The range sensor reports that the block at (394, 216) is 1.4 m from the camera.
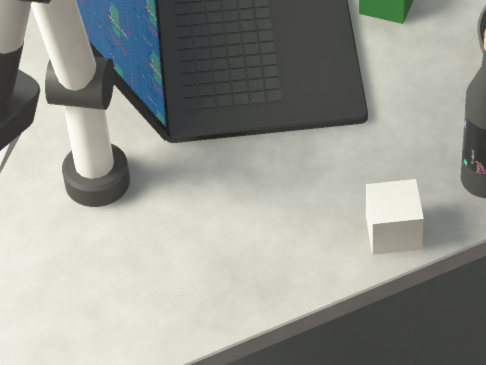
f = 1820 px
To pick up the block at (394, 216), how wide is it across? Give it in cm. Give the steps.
Distance = 140.0 cm (as stated)
Edge pixels: (366, 219), (422, 213)
Size in the image = √((422 − 366)² + (219 − 213)²) = 56 px
Actual size = distance × size in the image / focal length = 140.0 × 56 / 1820 = 4.3 cm
